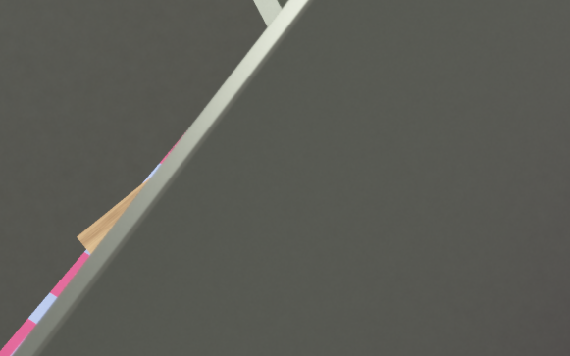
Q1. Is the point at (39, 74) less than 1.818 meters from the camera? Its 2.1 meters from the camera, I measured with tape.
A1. no

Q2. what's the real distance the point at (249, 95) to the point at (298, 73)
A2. 0.029 meters

